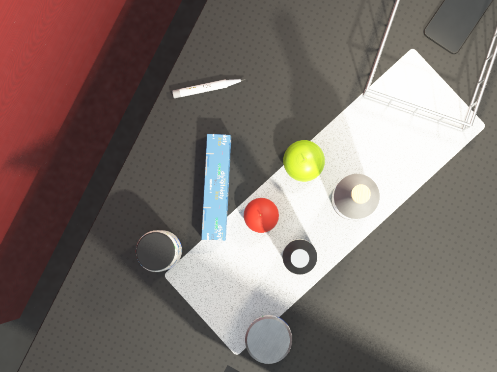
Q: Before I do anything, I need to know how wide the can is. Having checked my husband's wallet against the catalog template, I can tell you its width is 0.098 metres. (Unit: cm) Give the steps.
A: Depth: about 194.1 cm
Edge pixels: (245, 339), (291, 339)
Size in the image = 291 - 245 = 46 px
Focal length: about 1080 px
Physical size = depth * size in the image / focal length = 194.1 * 46 / 1080 = 8.3 cm
